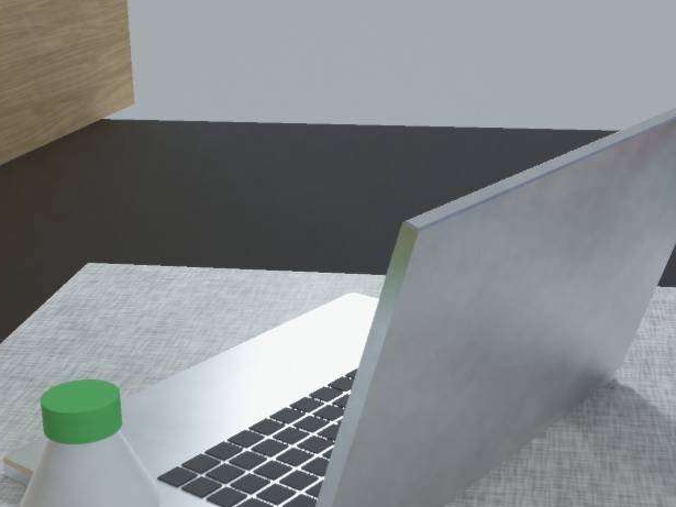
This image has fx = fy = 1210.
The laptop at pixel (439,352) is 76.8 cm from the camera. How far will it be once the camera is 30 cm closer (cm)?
46.8 cm
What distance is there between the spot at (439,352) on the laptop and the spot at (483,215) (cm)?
10.3 cm
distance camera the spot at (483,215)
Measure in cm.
71.4 cm
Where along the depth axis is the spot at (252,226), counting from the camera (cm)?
523.7 cm
